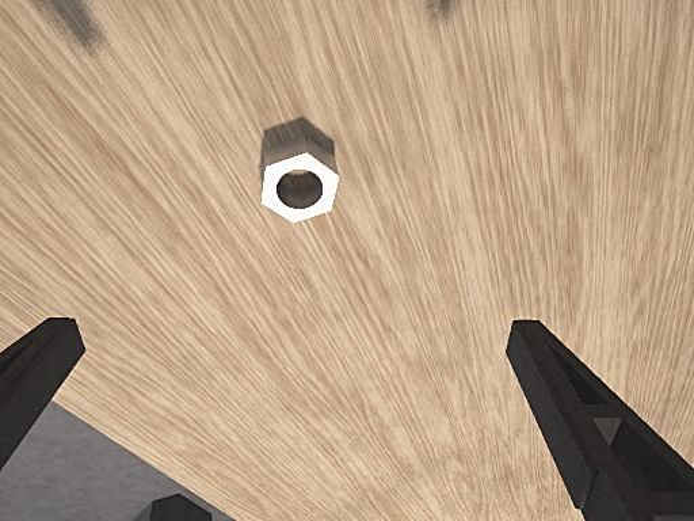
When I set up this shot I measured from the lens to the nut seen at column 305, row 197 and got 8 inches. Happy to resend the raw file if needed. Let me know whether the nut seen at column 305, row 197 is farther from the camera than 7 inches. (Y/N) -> Y
